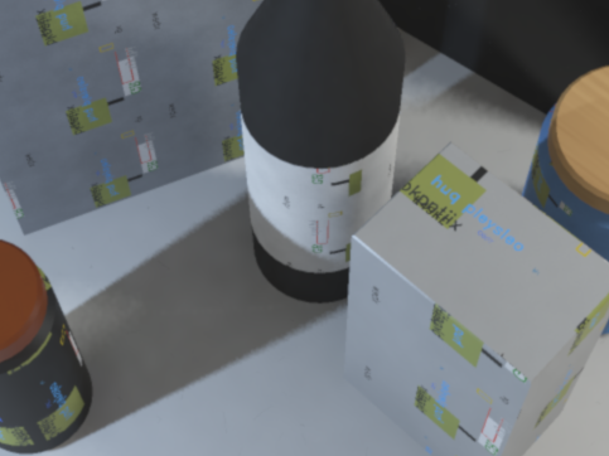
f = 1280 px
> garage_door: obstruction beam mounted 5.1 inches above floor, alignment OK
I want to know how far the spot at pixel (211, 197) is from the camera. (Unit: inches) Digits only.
29.5
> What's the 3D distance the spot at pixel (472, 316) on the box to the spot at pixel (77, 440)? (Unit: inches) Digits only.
10.1
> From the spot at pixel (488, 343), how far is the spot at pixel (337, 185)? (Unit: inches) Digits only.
4.7
